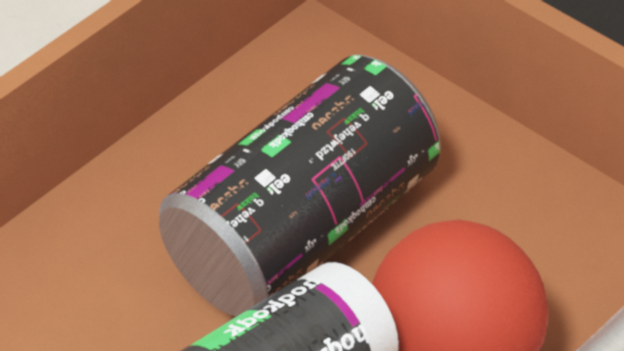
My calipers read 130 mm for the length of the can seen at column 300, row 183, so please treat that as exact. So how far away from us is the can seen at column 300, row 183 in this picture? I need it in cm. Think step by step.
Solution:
Physical size = 13.0 cm (from the question)
Edge pixels: (183, 277), (420, 93)
Size in pixels = √((420 - 183)² + (277 - 93)²) = 300 px
Focal length ≈ 1840 px
Distance from the camera = focal length × physical size / size in pixels = 1840 × 13.0 / 300 = 79.7 cm
